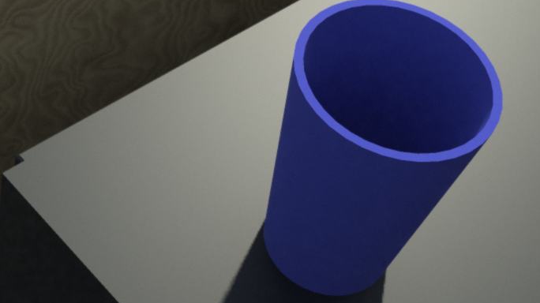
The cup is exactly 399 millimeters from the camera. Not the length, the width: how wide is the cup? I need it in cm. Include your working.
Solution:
Depth = 39.9 cm, as given
Edges: (288, 86), (437, 203)
Size in the image = √((437 − 288)² + (203 − 86)²) = 189 px
Focal length ≈ 1250 px
Real size = depth × size in the image / focal length = 39.9 × 189 / 1250 = 6.0 cm
